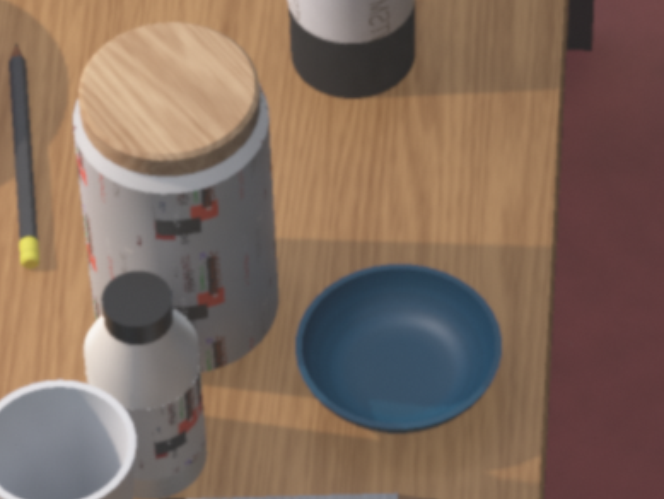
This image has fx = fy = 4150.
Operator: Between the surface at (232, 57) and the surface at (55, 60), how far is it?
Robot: Close to 0.22 m.
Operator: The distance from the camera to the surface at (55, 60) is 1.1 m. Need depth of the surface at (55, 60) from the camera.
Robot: 1.1 m from the camera.
